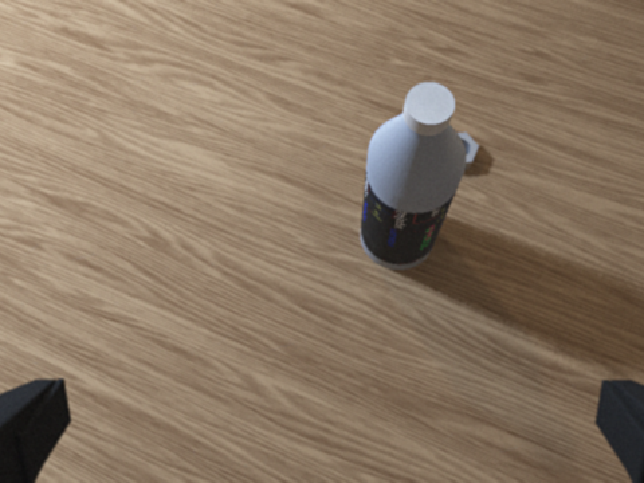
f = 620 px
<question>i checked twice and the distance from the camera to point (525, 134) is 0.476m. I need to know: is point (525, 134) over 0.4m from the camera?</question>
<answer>Yes.</answer>
